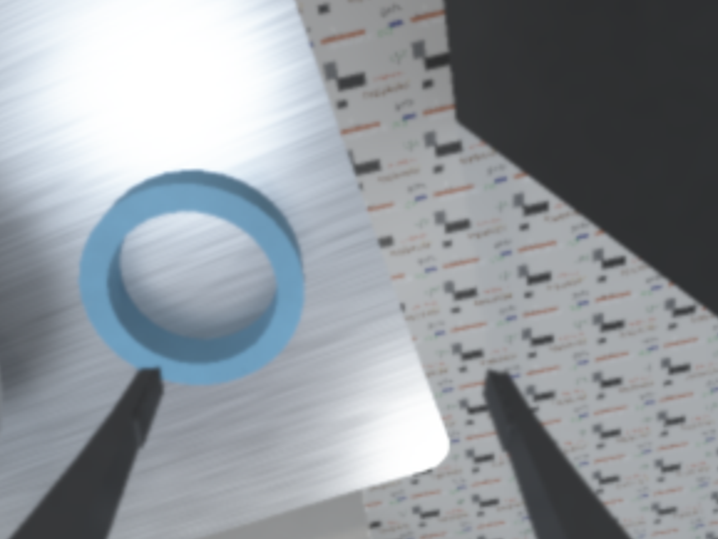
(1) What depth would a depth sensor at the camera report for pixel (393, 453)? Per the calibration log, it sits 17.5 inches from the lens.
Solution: 17.5 inches
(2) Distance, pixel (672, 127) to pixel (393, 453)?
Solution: 17 inches
